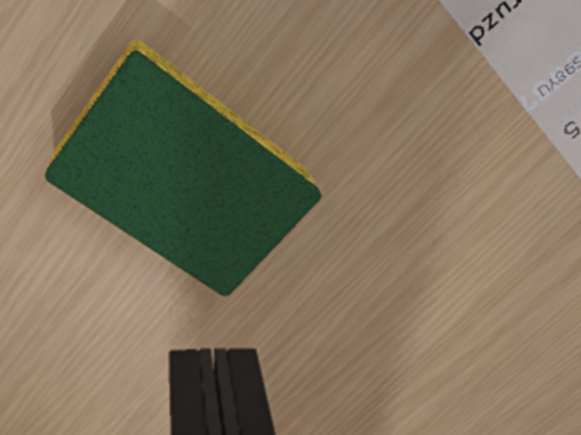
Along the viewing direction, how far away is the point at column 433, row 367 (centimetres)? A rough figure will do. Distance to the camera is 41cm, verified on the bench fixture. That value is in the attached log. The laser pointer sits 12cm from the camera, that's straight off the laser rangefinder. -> 41cm.
